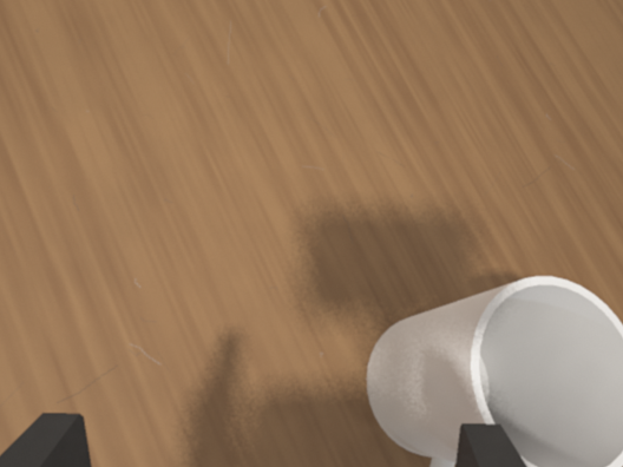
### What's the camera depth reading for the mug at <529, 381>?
0.242 m

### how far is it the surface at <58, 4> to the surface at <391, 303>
0.239 m

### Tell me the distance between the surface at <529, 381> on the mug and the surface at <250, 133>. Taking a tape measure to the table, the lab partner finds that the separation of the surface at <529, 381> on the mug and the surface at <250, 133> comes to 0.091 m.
0.091 m

